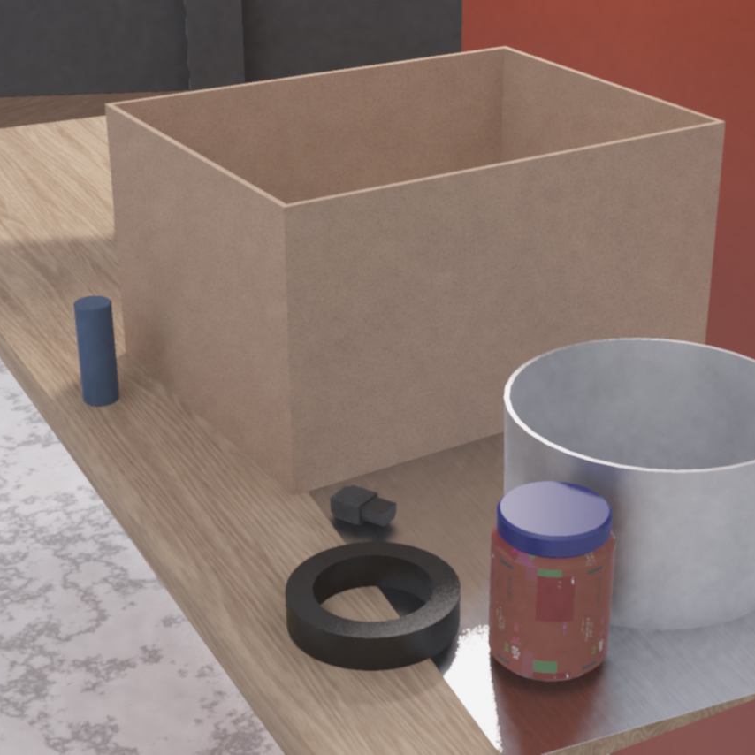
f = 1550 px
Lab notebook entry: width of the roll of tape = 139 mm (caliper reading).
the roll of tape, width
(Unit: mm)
139 mm
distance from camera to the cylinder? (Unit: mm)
1591 mm
